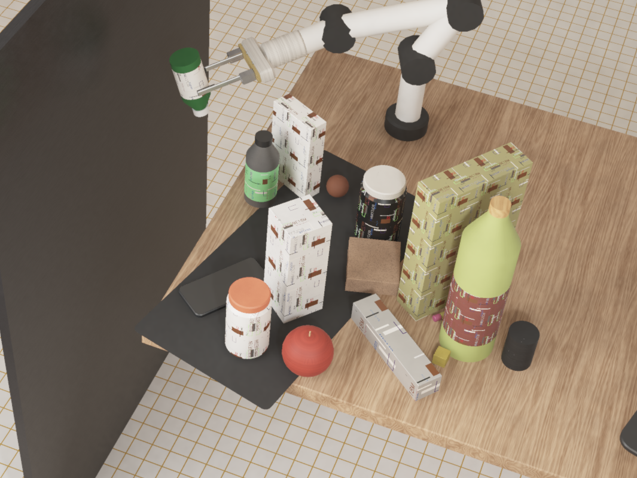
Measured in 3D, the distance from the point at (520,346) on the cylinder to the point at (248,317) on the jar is 0.42 m.
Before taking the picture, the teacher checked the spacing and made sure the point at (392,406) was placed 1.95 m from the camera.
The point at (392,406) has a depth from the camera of 1.95 m.
